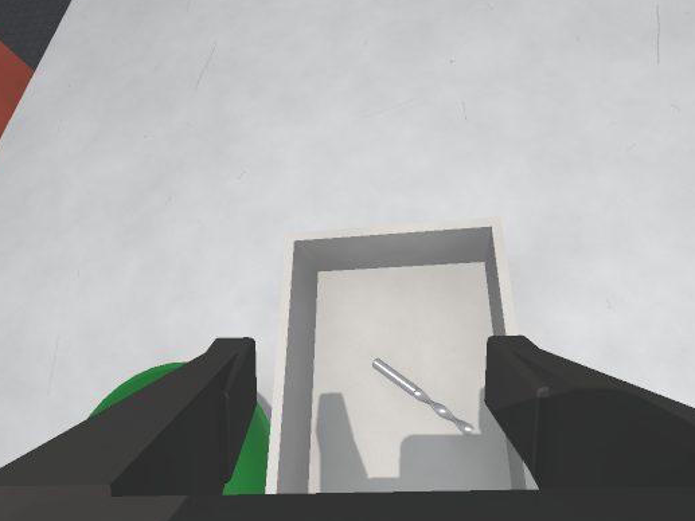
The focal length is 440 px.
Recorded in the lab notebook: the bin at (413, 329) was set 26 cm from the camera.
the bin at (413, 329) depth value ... 26 cm
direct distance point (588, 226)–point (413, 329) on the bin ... 12.2 cm
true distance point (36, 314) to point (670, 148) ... 44 cm
